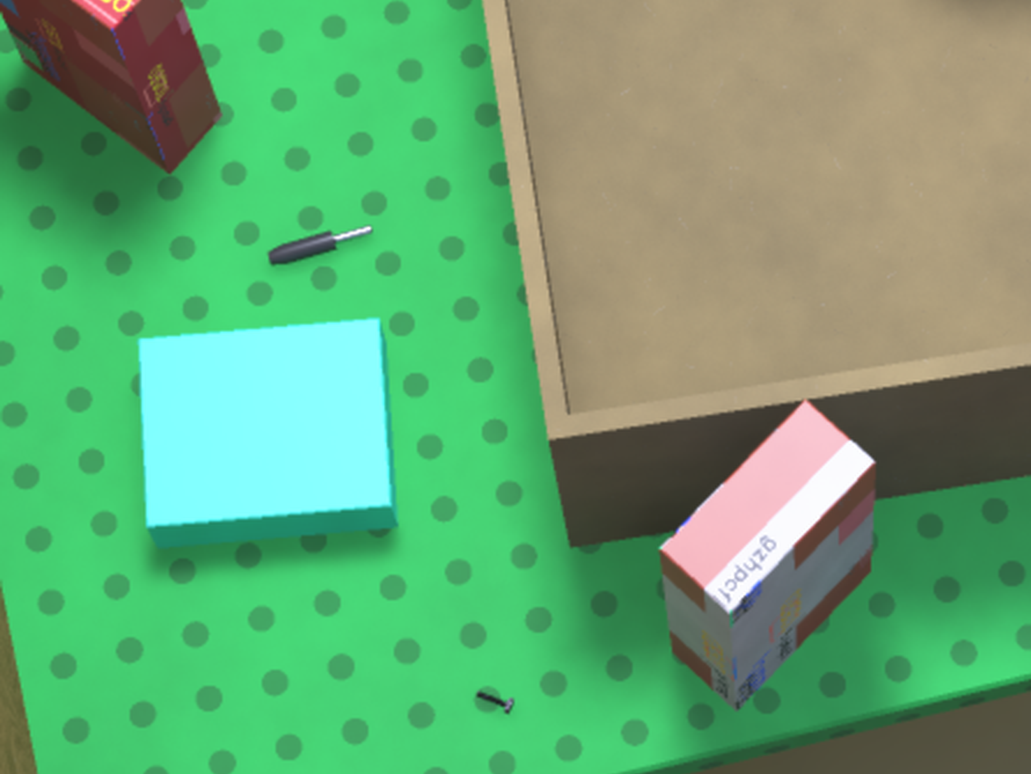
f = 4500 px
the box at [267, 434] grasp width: 0.11 m.
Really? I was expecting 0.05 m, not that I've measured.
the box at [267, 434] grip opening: 0.11 m.
